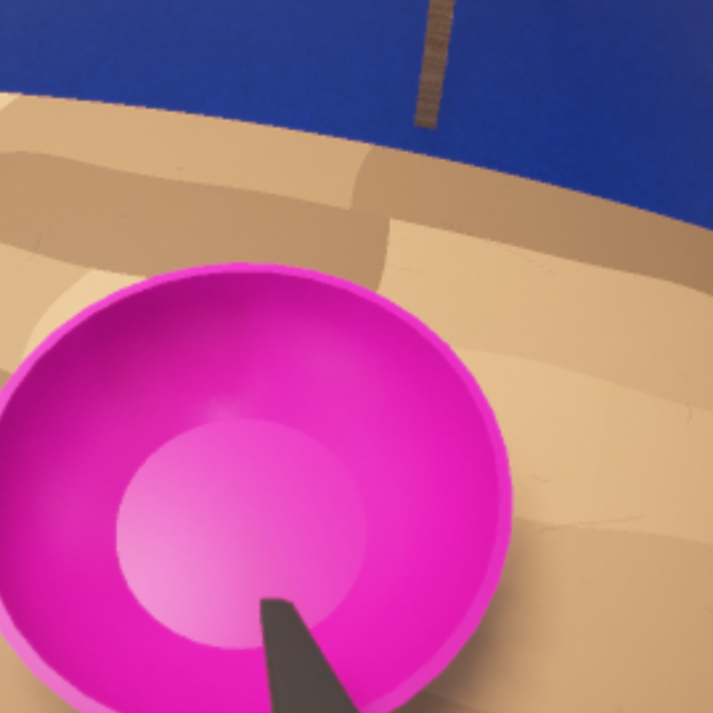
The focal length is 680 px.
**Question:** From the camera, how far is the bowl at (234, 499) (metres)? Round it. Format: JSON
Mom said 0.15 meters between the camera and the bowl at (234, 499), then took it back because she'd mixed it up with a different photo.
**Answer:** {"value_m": 0.17}

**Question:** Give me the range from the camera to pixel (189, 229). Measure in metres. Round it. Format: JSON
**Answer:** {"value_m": 0.23}

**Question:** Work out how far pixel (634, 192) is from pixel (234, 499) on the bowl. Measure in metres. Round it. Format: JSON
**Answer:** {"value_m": 1.62}

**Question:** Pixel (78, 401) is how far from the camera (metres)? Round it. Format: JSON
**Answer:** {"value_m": 0.16}

